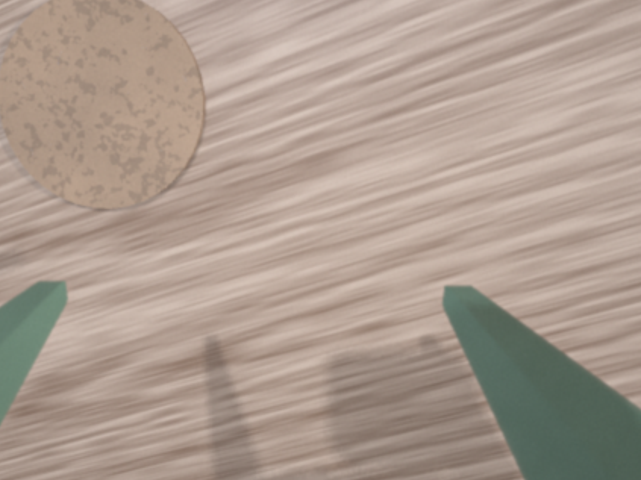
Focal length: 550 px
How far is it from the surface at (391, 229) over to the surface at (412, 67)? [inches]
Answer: 2.4 inches
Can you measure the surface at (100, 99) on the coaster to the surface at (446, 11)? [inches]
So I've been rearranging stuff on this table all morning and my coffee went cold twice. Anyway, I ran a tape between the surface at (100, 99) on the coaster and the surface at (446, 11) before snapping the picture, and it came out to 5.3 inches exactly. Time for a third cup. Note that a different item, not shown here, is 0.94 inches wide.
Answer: 5.3 inches
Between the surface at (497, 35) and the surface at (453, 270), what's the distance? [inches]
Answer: 3.5 inches
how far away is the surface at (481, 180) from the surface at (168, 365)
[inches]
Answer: 5.9 inches
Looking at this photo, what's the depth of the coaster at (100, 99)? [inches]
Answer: 8.2 inches
